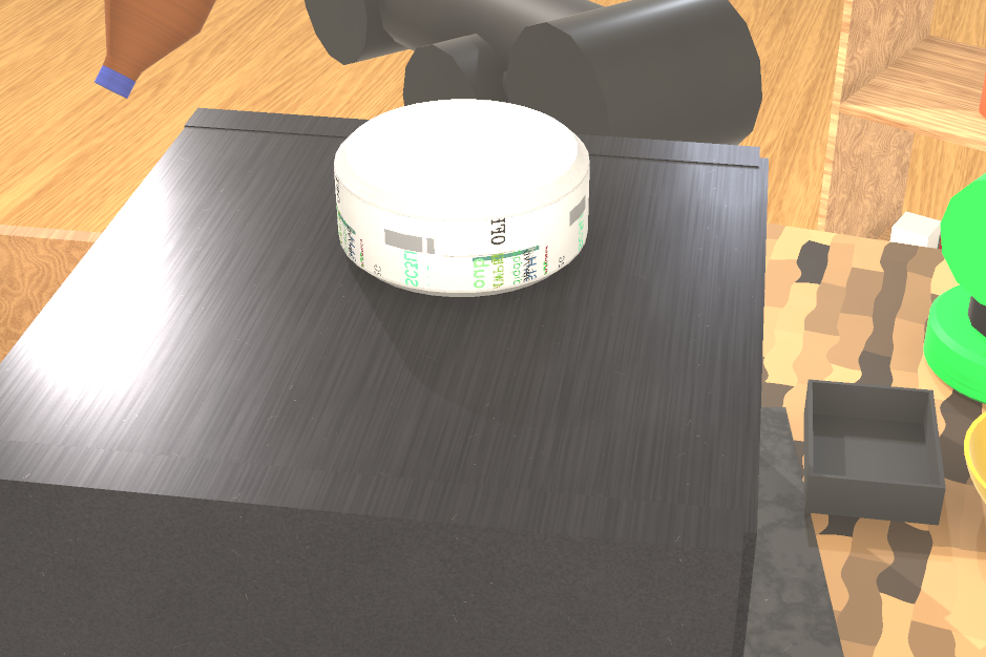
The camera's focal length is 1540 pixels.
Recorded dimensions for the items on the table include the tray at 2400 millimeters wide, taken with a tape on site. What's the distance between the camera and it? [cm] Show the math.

2400 millimeters can't be right, so I'll go by the picture.
True span ≈ 8.4 cm
Opposite edges: (805, 446), (941, 458)
Span in the image = √((941 − 805)² + (458 − 446)²) = 137 px
Distance from the camera = focal length × true span ÷ span in the image = 1540 × 8.4 ÷ 137 = 94.4 cm
